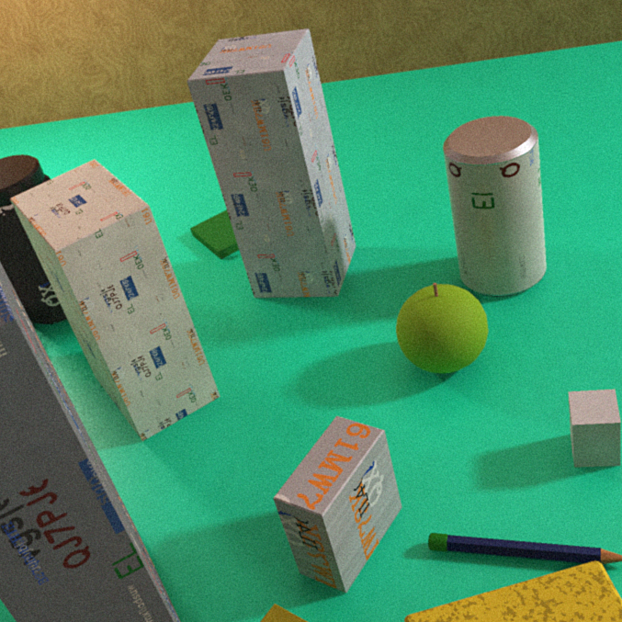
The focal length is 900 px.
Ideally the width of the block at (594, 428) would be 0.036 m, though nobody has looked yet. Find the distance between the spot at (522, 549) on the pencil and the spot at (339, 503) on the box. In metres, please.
0.108 meters.
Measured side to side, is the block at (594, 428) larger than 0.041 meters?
Nope.
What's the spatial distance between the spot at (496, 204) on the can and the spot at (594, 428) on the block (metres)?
0.185 meters.
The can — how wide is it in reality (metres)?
0.064 meters.
